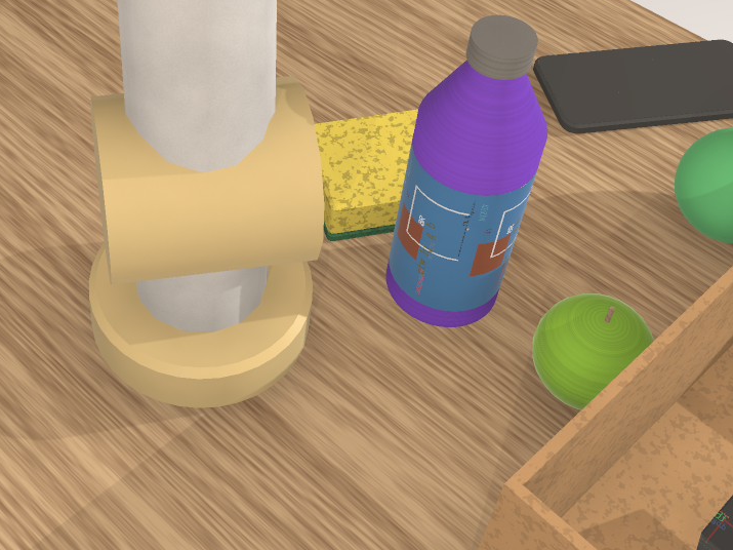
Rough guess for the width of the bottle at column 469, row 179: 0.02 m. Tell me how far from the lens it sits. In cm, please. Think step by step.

True size ≈ 6.0 cm
Edges: (410, 152), (530, 188)
Size in pixels = √((530 − 410)² + (188 − 152)²) = 125 px
Focal length ≈ 1170 px
Distance from the camera = focal length × true size / size in pixels = 1170 × 6.0 / 125 = 56.2 cm
